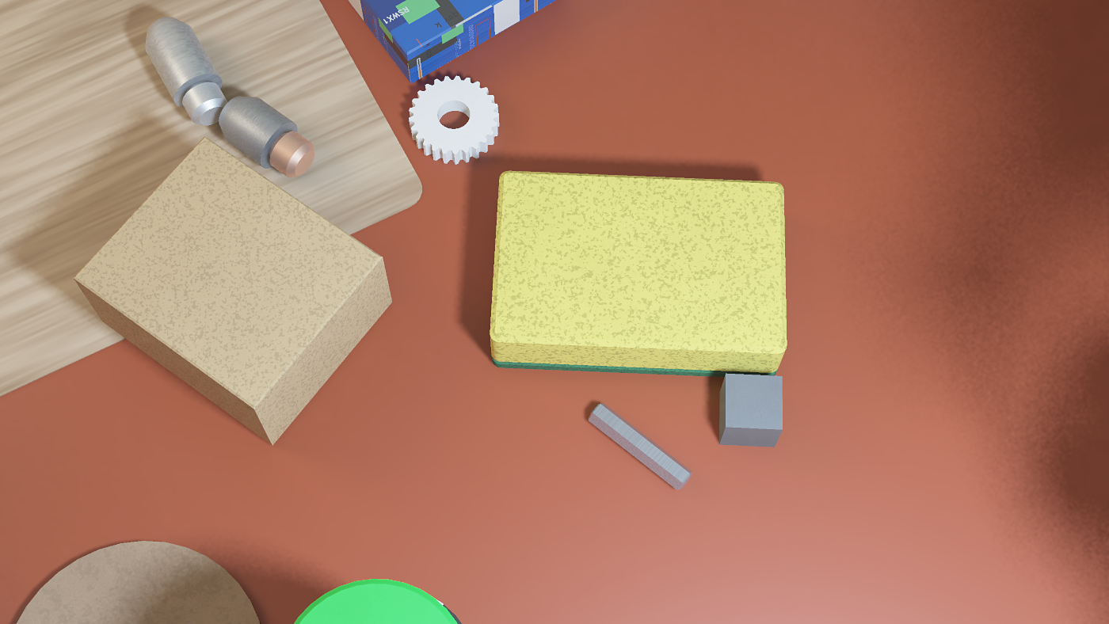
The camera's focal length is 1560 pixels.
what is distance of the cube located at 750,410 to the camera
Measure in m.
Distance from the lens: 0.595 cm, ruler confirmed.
About 0.595 m, going by the photo. Is 0.595 cm a typo?

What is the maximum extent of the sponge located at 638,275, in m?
~0.114 m

